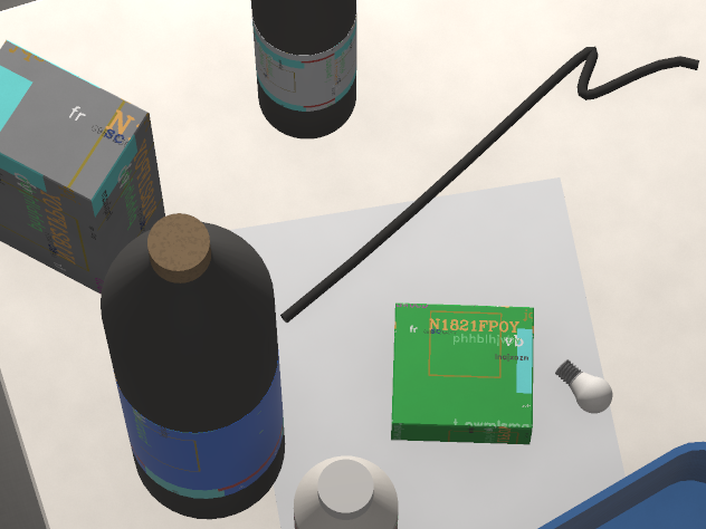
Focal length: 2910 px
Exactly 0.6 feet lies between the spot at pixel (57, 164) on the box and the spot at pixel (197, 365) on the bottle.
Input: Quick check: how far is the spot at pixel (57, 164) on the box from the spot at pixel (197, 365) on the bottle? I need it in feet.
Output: 0.6 feet
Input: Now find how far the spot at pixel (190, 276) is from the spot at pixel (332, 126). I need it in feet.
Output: 1.1 feet
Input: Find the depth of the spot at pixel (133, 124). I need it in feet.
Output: 4.9 feet
